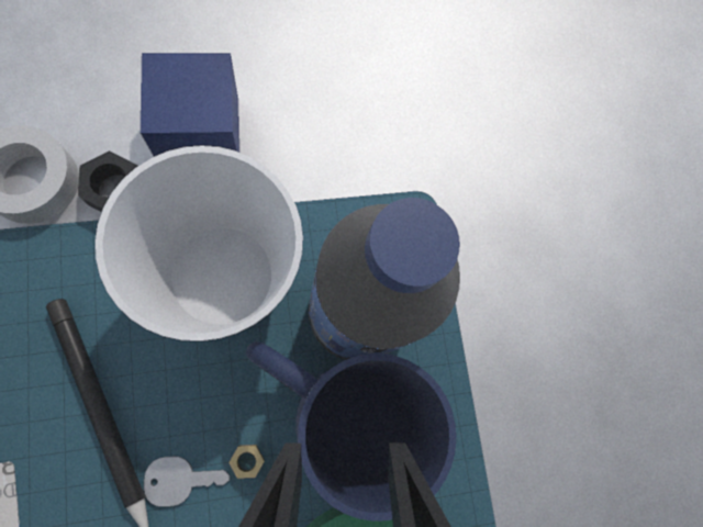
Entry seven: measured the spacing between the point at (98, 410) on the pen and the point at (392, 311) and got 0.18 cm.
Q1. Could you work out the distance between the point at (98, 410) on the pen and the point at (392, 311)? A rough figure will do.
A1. It looks closer to 0.18 m, so I'd double-check that 0.18 cm.

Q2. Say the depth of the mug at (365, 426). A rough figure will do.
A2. Around 0.31 m

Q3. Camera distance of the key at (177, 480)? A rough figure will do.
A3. Around 0.29 m

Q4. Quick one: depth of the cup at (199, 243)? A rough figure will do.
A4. Around 0.32 m

